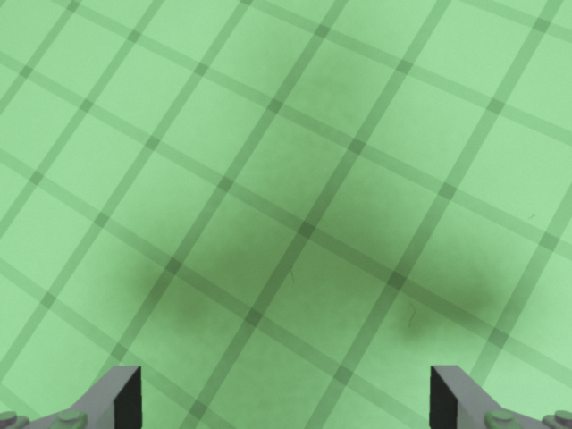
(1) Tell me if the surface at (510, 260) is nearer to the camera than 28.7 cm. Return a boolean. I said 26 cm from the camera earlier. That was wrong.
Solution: true
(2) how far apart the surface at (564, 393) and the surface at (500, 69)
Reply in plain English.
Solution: They're about 14.1 cm apart.
